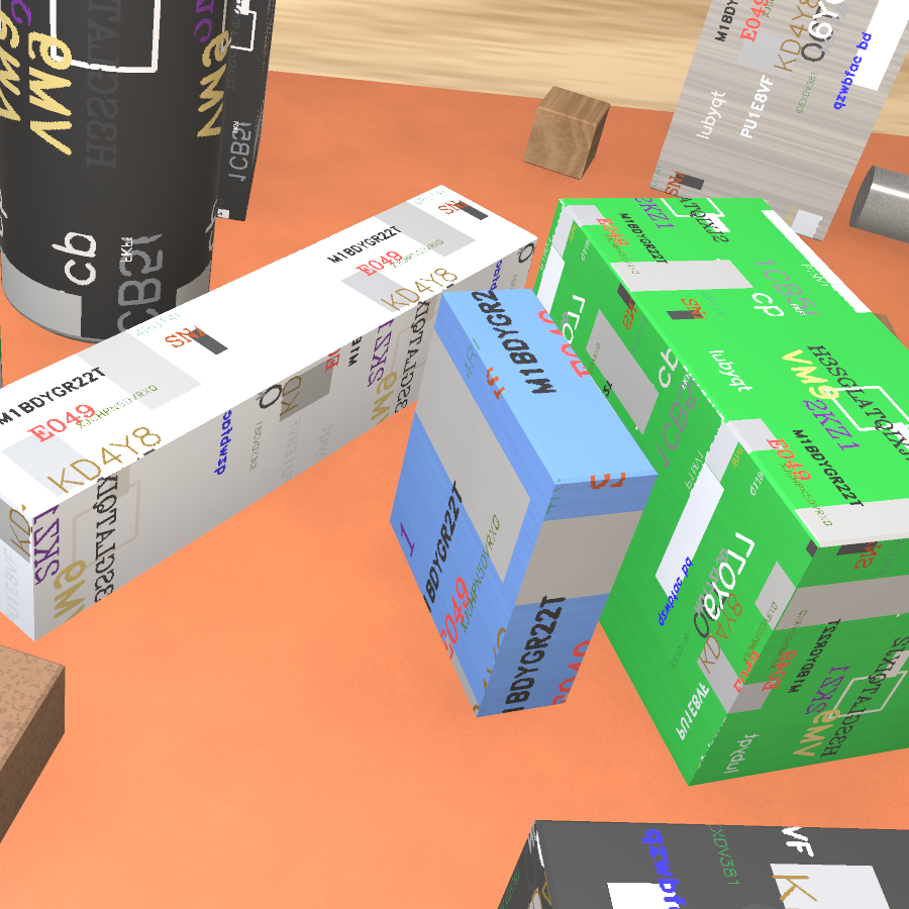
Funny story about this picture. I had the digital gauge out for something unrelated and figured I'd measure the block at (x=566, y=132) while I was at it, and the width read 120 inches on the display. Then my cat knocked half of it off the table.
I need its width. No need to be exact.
That 120 inches doesn't fit this picture. I'd estimate 1 inch.
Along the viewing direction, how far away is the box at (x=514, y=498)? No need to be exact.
11 inches
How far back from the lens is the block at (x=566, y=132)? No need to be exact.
20 inches
